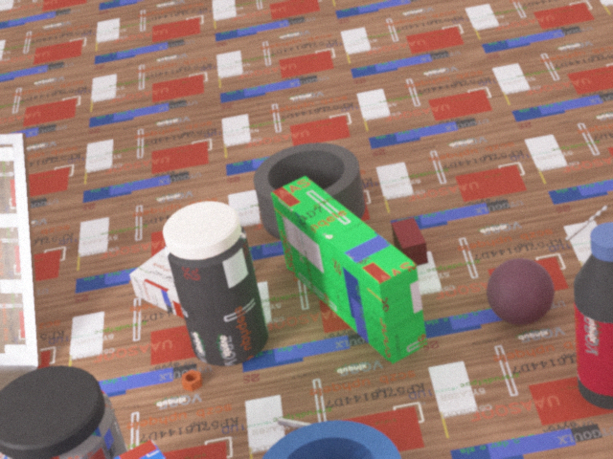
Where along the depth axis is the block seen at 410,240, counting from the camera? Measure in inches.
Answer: 45.8 inches.
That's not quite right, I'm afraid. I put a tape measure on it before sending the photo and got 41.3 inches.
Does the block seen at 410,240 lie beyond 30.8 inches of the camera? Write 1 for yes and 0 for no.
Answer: 1
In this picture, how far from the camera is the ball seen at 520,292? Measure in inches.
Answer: 37.2 inches.
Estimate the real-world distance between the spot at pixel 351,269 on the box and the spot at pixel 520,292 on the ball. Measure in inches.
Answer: 5 inches.
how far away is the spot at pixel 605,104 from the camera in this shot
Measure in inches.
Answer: 47.5 inches.
